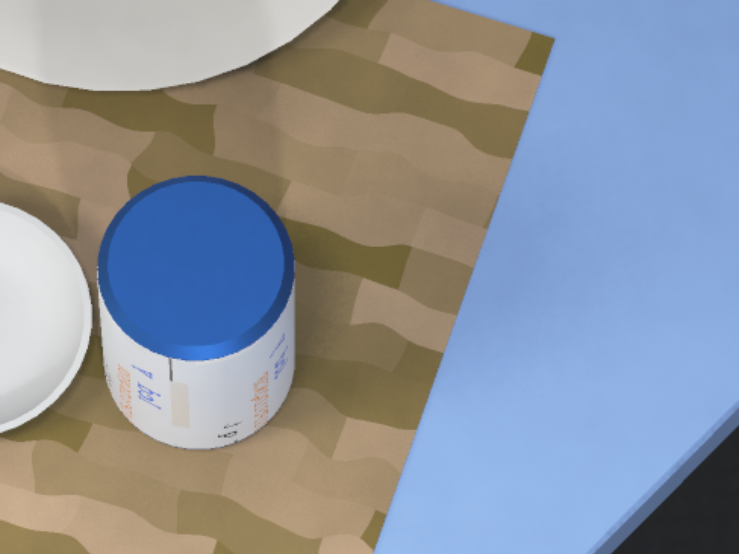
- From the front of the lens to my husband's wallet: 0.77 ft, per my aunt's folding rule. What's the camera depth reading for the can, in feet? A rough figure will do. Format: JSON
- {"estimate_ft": 8}
